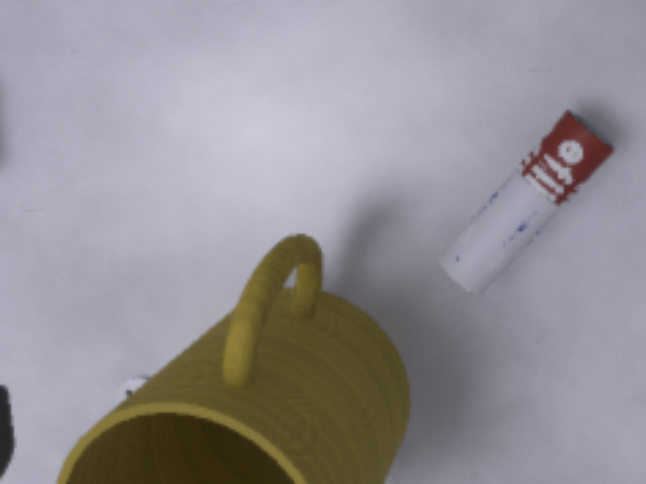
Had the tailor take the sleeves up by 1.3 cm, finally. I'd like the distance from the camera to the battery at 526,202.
28.5 cm
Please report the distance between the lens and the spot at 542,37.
28.9 cm
